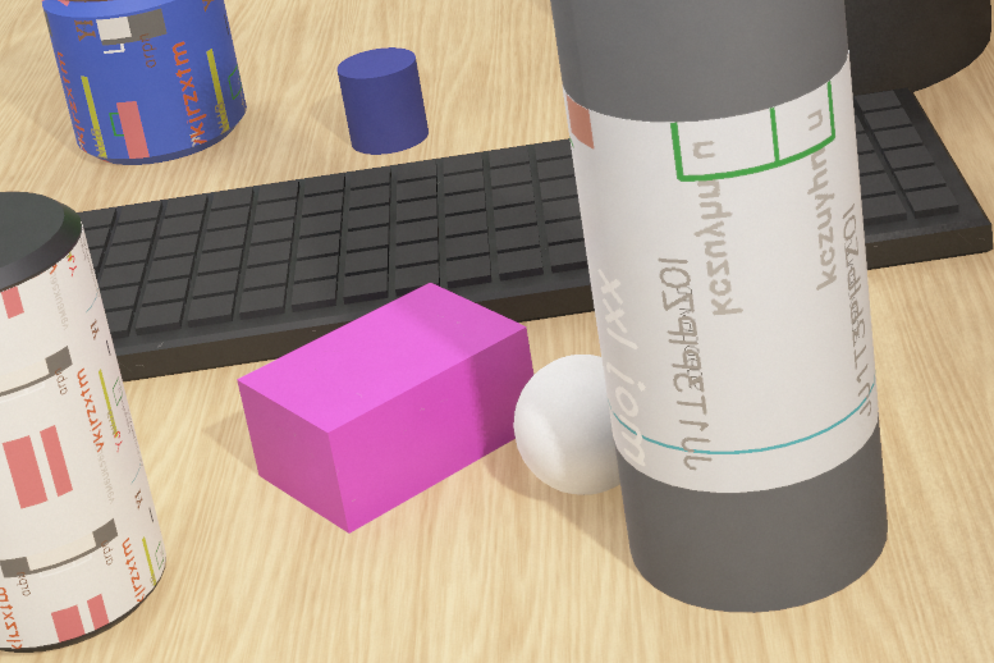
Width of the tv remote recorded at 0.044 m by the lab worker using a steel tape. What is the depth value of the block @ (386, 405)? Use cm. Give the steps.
True size: about 9.7 cm
Edges: (259, 473), (528, 338)
Size in the image = sqrt((528 - 259)^2 + (473 - 338)^2) = 301 px
Focal length: about 2050 px
Depth = focal length * true size / size in the image = 2050 * 9.7 / 301 = 66.1 cm
